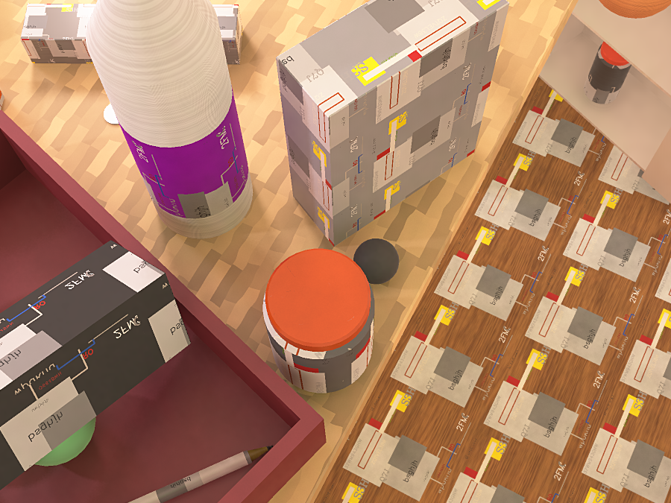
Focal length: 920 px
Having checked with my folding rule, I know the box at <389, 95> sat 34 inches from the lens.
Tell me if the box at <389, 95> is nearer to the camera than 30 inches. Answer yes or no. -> no
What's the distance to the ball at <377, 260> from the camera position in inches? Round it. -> Depth: 40 inches.
